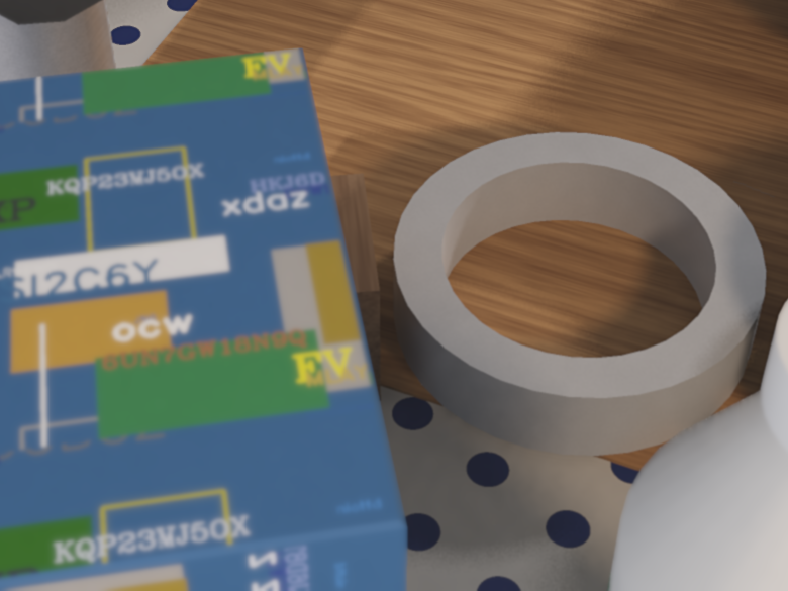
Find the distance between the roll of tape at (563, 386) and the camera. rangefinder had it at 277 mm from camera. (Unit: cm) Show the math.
Depth ≈ 27.7 cm, as given
So the depth is 27.7 cm.
